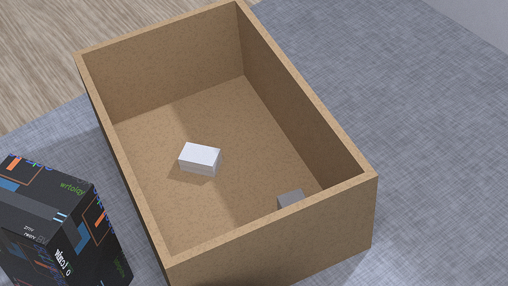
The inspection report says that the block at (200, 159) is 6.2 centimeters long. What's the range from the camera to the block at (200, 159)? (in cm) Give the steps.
Actual size = 6.2 cm (as stated)
Opposite edges: (180, 155), (220, 163)
Apparent size = √((220 - 180)² + (163 - 155)²) = 41 px
Focal length ≈ 660 px
Distance from the camera = focal length × actual size / apparent size = 660 × 6.2 / 41 = 99.8 cm
